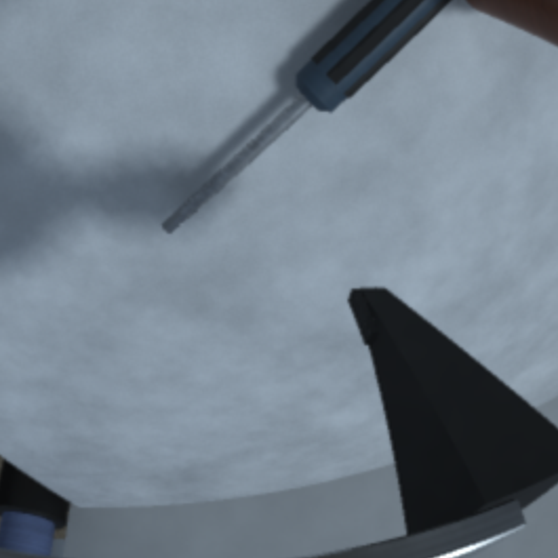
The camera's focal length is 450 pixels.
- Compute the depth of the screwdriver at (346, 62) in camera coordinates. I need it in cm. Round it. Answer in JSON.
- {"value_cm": 12}
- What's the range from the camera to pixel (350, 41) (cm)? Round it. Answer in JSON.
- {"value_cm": 12}
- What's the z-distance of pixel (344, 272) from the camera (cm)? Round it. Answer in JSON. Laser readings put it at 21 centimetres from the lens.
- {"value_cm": 21}
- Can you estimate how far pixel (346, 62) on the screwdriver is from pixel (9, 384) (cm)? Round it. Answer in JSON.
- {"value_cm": 26}
